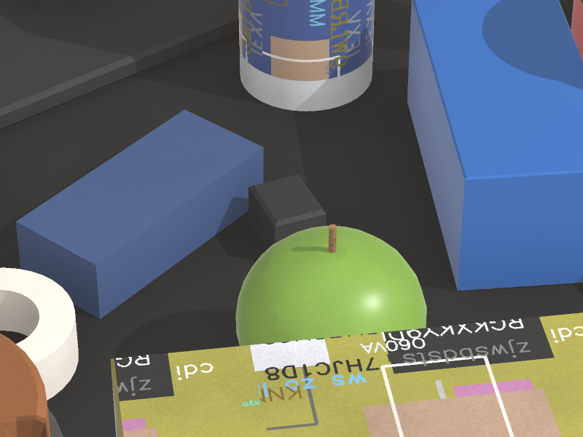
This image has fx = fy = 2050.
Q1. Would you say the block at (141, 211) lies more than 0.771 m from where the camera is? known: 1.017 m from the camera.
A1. Yes

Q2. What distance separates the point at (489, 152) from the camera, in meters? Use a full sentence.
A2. The distance between the lens and the point at (489, 152) is 0.994 m.

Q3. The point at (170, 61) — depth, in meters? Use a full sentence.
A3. Measured from the camera, the point at (170, 61) is 1.186 m away.

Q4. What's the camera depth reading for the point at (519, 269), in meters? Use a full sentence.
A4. The distance between the lens and the point at (519, 269) is 1.016 m.

